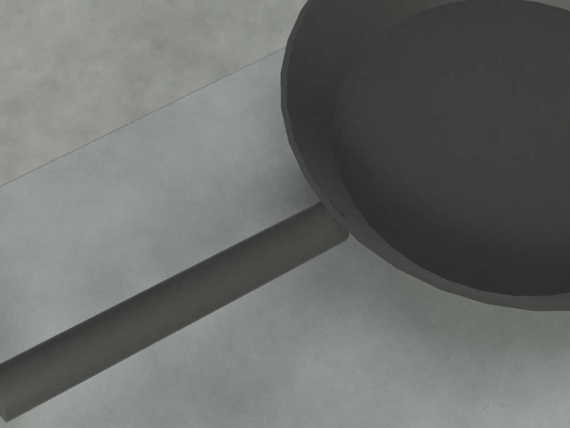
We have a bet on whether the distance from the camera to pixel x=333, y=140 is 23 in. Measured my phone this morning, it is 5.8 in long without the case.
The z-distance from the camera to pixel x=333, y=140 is 21.8 in.
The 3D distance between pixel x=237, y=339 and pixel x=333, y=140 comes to 4.7 in.
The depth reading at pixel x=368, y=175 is 21.4 in.
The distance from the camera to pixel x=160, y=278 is 20.5 in.
